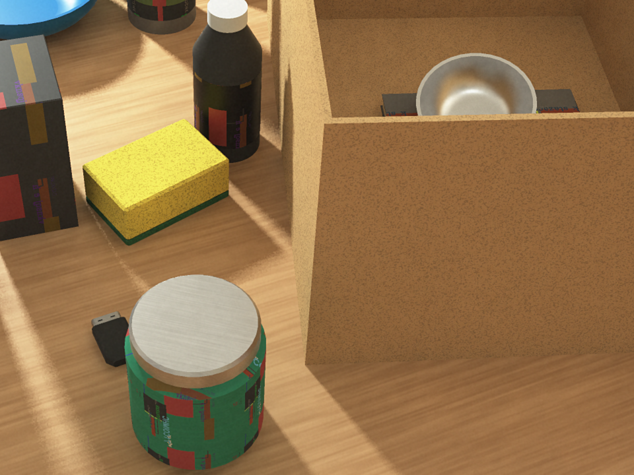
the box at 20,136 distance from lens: 0.82 m
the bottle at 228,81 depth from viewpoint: 0.9 m
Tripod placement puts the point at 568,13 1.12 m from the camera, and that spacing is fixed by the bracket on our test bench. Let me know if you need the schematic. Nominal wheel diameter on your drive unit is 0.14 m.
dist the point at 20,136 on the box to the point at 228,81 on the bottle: 0.17 m
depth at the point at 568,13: 1.12 m
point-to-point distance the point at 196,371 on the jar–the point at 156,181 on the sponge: 0.23 m
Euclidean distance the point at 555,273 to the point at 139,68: 0.44 m
